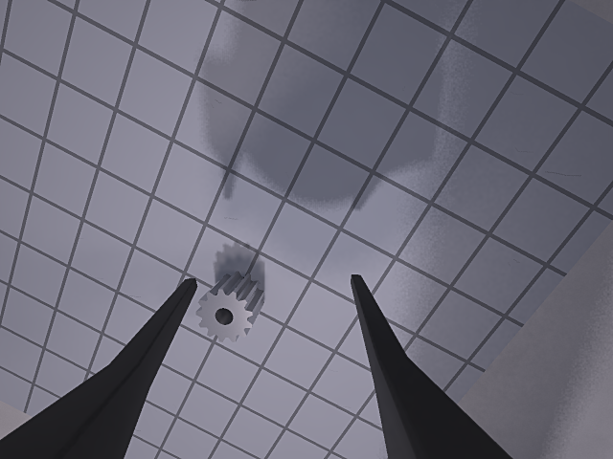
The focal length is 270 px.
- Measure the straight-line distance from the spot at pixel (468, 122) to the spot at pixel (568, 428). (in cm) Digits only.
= 18.2
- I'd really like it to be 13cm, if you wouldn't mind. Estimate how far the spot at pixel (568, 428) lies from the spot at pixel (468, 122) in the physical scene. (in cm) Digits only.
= 18.2
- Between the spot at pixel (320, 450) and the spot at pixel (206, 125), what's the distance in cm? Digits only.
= 20.9
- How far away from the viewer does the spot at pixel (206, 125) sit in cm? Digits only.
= 13.8
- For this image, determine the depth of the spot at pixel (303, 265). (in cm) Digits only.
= 14.9
